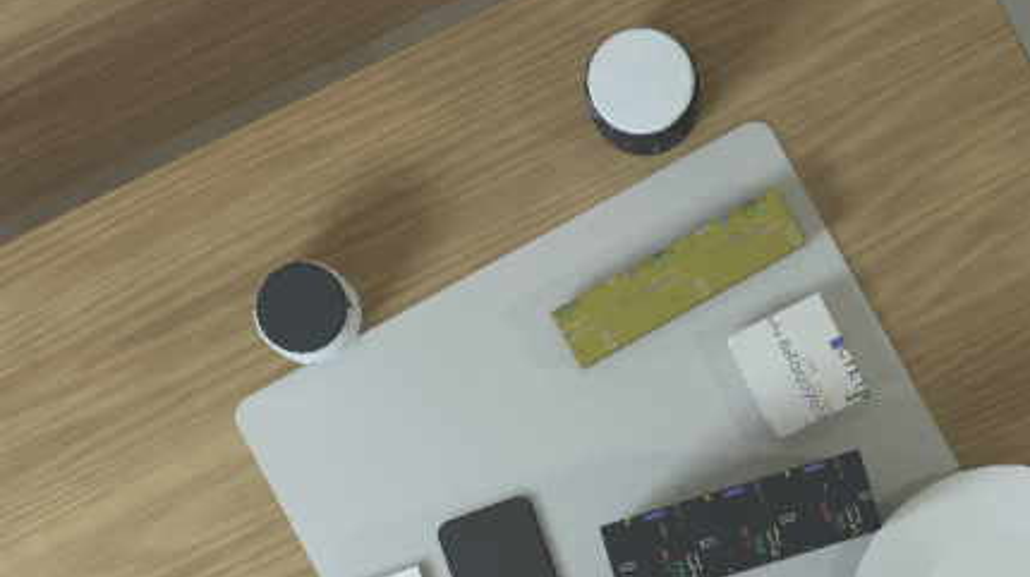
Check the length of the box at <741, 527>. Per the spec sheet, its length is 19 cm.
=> 19 cm
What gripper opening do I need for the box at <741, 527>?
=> around 6 cm
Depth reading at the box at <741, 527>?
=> around 288 cm
